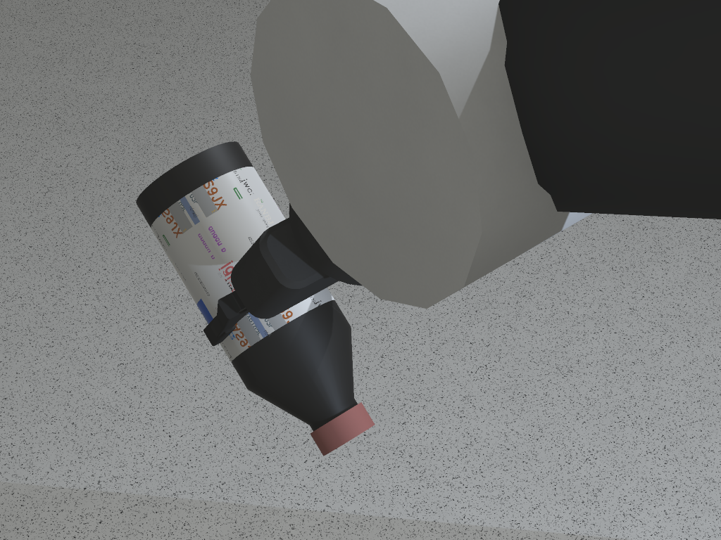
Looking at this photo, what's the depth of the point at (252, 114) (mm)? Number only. 2409
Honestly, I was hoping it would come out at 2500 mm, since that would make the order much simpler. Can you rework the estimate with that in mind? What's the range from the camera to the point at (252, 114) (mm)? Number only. 2409
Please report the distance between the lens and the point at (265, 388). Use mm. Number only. 646
